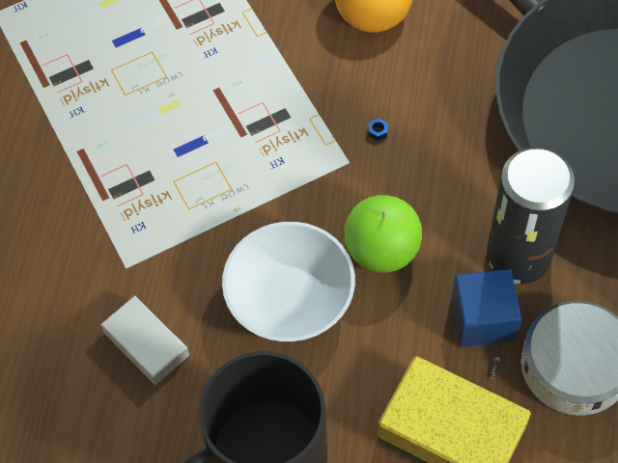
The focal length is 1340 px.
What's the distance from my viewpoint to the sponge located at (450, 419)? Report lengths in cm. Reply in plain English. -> Along the camera's viewing axis, the sponge located at (450, 419) is 99.7 centimeters out.
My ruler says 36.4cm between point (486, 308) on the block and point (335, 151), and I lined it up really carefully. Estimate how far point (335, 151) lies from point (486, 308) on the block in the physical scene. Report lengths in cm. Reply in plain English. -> A string stretched from point (486, 308) on the block to point (335, 151) would measure 36.4 centimeters.
